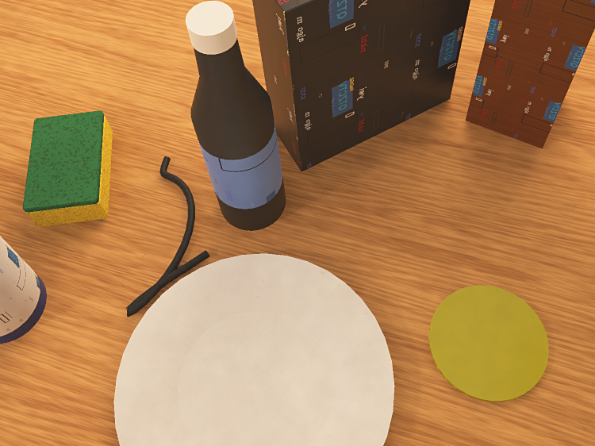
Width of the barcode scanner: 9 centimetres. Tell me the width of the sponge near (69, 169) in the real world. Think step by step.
Distance from the camera ≈ 61.0 cm
Edges: (28, 166), (110, 170)
Span in the image = √((110 - 28)² + (170 - 166)²) = 82 px
Focal length ≈ 670 px
Actual span = distance from the camera × span in the image / focal length = 61.0 × 82 / 670 = 7.5 cm
